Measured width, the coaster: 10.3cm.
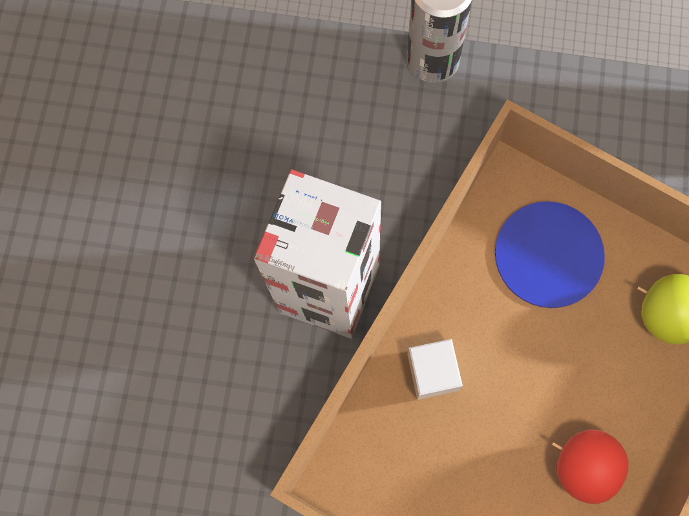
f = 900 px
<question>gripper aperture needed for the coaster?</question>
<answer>10.3cm.</answer>
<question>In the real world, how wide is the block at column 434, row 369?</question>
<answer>4cm.</answer>
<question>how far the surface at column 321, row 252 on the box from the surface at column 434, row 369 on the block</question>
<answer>18.9cm.</answer>
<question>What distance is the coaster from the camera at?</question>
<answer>84.9cm.</answer>
